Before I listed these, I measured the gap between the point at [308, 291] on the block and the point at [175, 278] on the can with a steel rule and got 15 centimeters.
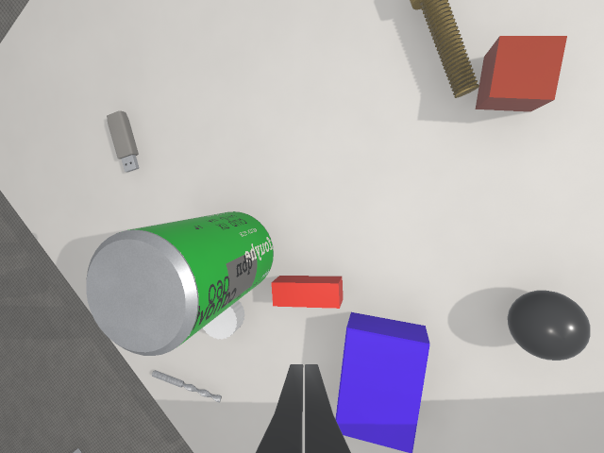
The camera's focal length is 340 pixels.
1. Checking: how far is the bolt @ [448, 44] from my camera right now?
27.9 centimeters.
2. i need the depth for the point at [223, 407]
40.4 centimeters.
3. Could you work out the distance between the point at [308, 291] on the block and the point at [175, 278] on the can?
15 centimeters.
